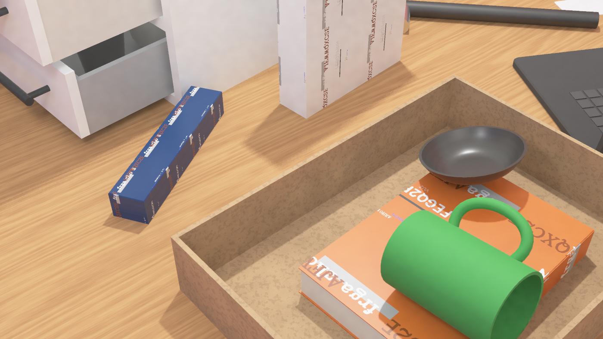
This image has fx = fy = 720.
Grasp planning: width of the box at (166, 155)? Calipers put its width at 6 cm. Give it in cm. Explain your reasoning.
True size = 6.0 cm (from the question)
Answer: 6.0 cm
